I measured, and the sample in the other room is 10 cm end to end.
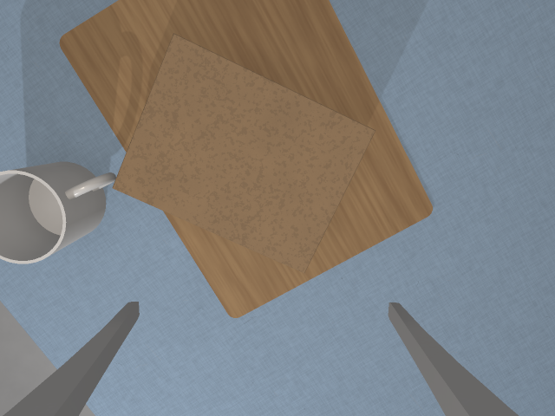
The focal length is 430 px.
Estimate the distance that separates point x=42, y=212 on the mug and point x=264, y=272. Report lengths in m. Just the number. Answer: 0.261
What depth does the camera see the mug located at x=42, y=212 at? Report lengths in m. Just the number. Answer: 0.485
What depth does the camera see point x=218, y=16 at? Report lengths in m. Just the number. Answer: 0.448
